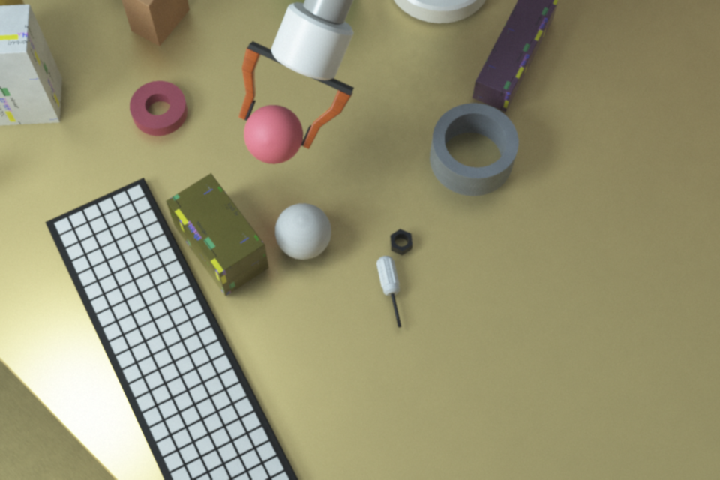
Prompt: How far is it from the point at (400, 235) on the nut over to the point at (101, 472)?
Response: 1072 mm.

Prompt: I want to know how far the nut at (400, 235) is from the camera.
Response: 1318 mm.

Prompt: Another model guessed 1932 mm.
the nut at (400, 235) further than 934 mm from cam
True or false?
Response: True.

